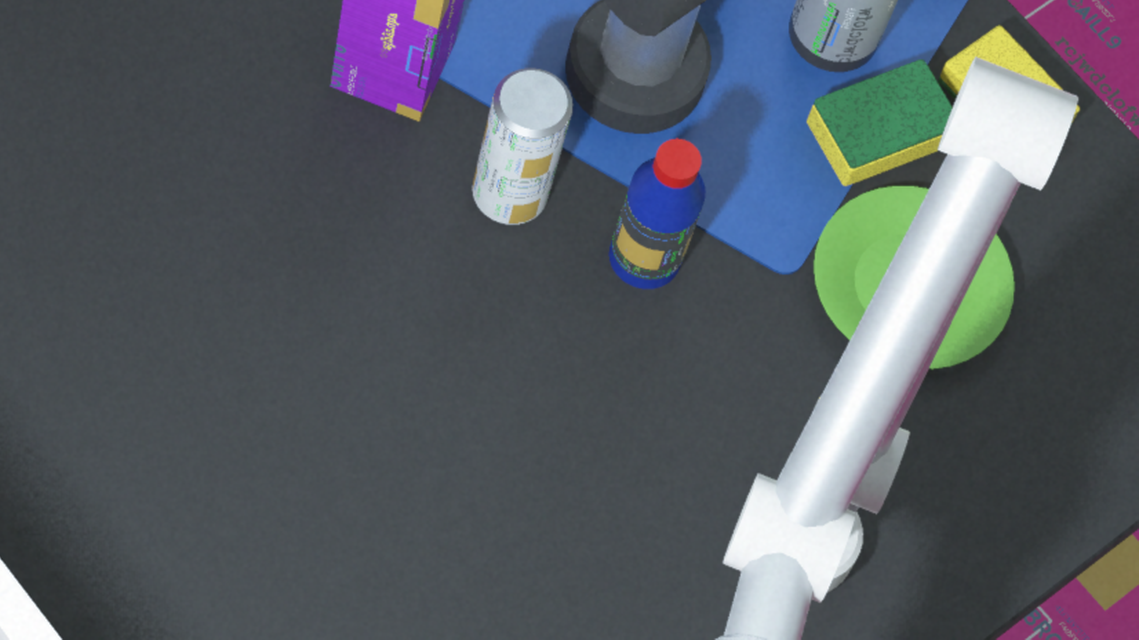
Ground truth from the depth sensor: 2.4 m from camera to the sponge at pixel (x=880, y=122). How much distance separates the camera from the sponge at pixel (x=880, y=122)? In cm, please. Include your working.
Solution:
Distance ≈ 240.0 cm (your figure)
Answer: 240.0 cm
